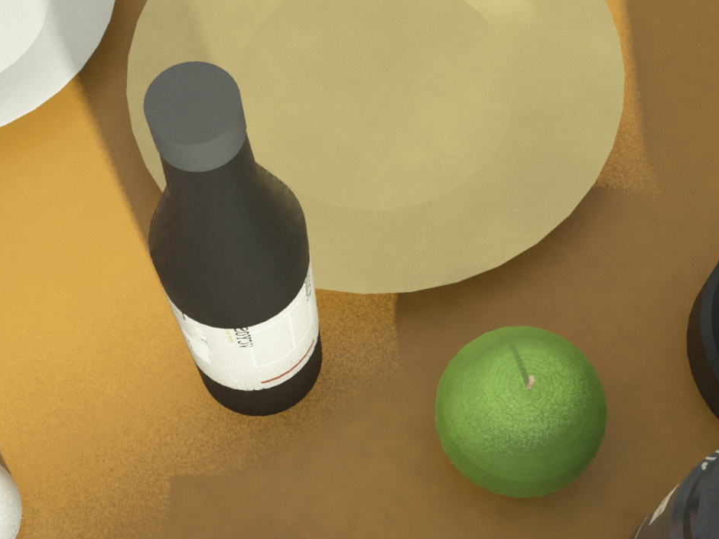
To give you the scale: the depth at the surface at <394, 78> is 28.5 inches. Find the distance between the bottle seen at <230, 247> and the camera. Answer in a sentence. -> The depth is 18.7 inches.
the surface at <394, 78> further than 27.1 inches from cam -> yes
